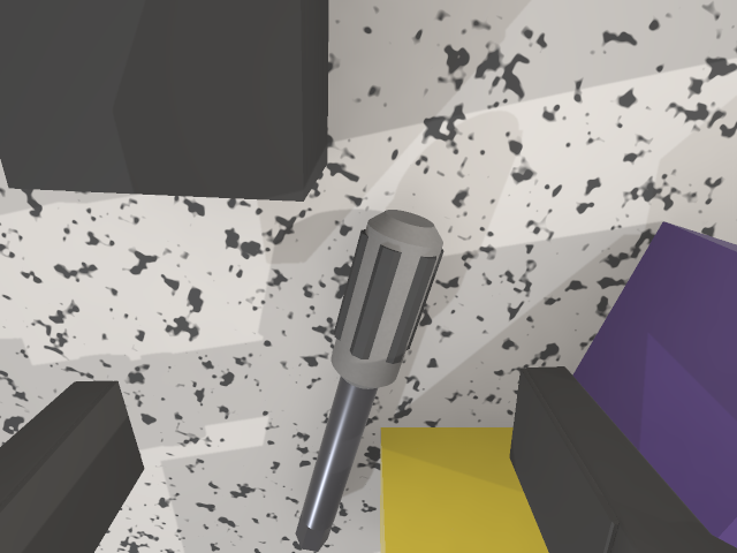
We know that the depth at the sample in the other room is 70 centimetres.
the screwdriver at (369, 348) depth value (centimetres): 9
